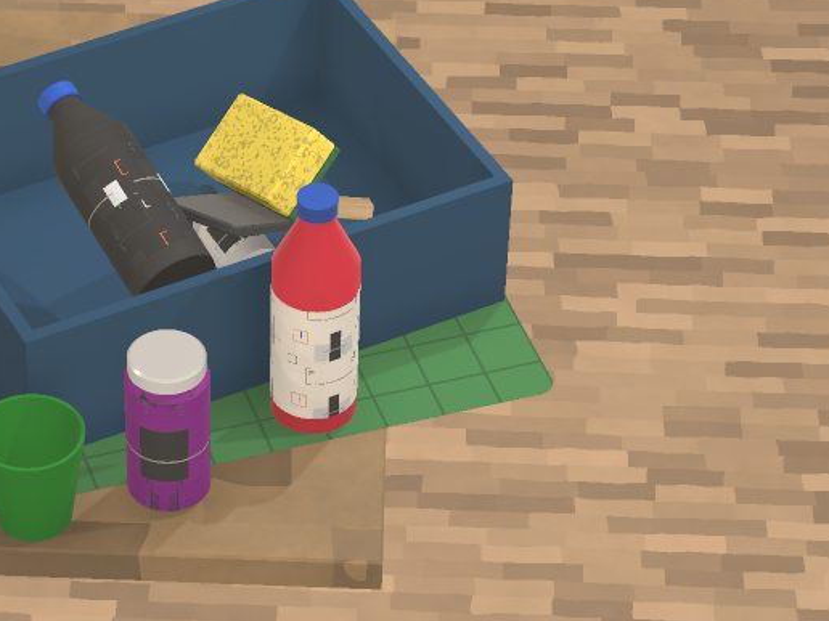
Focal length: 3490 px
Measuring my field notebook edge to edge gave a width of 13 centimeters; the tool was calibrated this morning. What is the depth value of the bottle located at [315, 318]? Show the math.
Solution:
Real size: about 6.3 cm
Edges: (272, 306), (359, 309)
Size in the image = sqrt((359 - 272)^2 + (309 - 306)^2) = 87 px
Depth = focal length * real size / size in the image = 3490 * 6.3 / 87 = 252.7 cm
